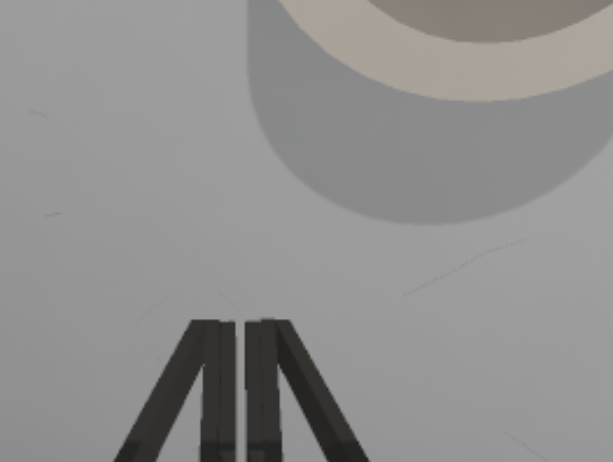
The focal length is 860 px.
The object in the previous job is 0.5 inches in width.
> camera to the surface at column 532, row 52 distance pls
roughly 7.3 inches
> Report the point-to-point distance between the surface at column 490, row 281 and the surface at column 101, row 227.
roughly 5.1 inches
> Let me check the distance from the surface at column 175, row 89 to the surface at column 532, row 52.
roughly 4.1 inches
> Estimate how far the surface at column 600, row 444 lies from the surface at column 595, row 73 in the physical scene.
roughly 7.8 inches
